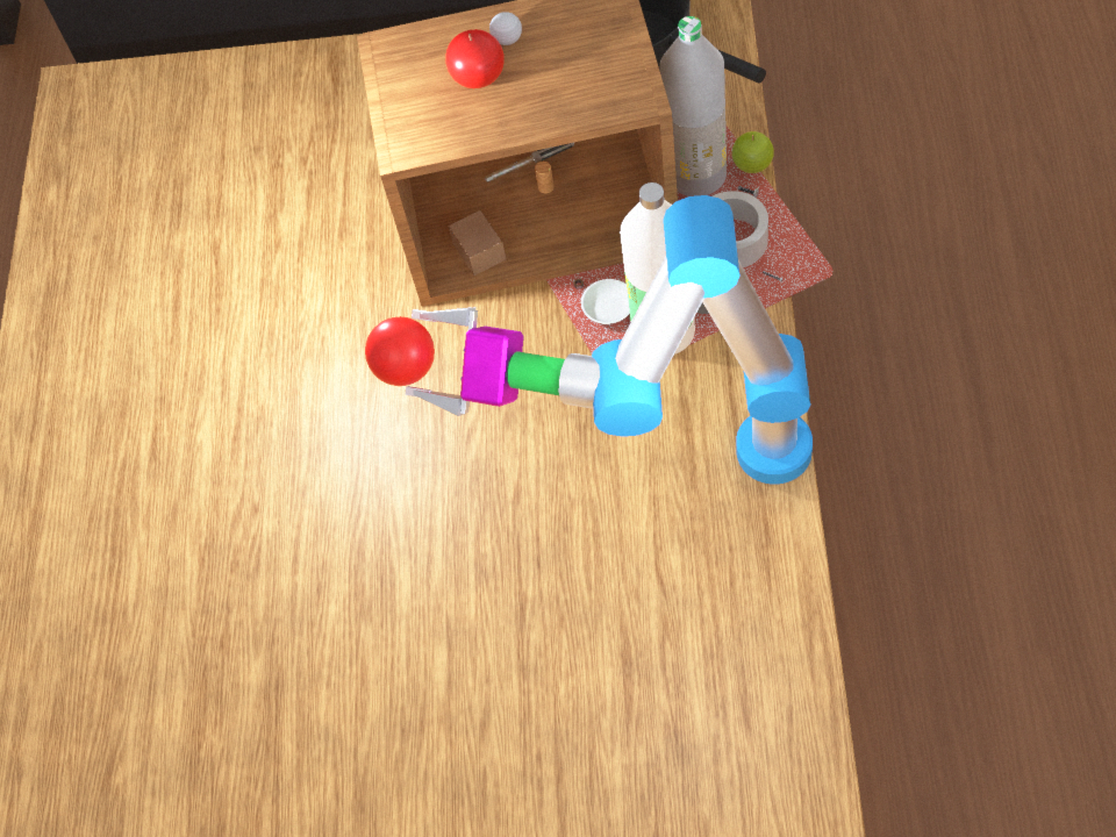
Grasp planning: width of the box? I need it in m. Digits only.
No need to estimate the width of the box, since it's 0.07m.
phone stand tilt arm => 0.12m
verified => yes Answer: 0.07
